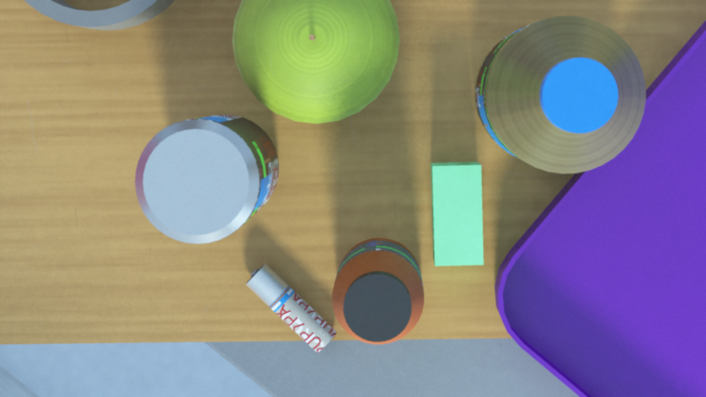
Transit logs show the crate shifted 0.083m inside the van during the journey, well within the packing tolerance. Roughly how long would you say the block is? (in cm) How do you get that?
Depth ≈ 81.8 cm
Opposite edges: (455, 162), (458, 264)
Apparent size = √((458 - 455)² + (264 - 162)²) = 102 px
Focal length ≈ 1710 px
Real size = depth × apparent size / focal length = 81.8 × 102 / 1710 = 4.9 cm
